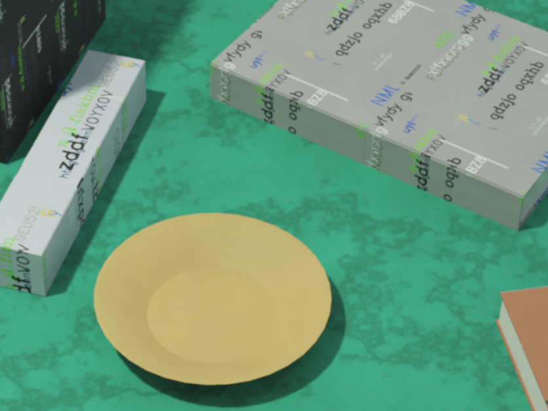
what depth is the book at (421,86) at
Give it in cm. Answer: 118.6 centimeters
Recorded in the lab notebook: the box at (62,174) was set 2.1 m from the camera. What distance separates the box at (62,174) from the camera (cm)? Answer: 210 centimeters
